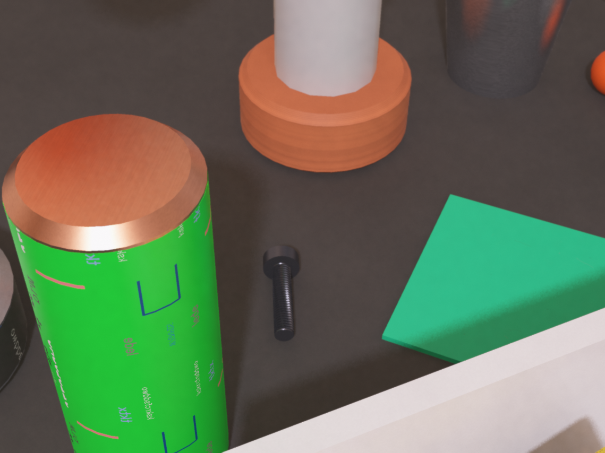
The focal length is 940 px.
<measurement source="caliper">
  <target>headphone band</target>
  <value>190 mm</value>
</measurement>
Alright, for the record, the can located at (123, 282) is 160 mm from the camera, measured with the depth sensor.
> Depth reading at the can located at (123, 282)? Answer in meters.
0.16 m.
